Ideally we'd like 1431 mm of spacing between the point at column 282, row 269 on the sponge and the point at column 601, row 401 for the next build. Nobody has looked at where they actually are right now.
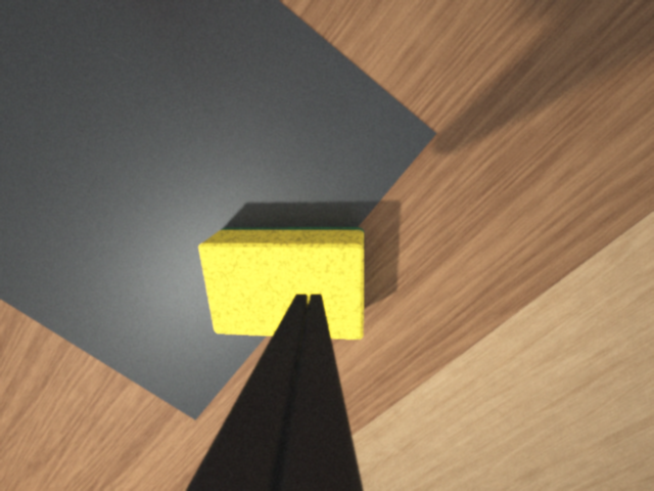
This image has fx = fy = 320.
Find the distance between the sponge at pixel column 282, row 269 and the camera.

213 mm

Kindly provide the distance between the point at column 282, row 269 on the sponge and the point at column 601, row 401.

1770 mm

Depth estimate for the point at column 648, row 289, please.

1172 mm

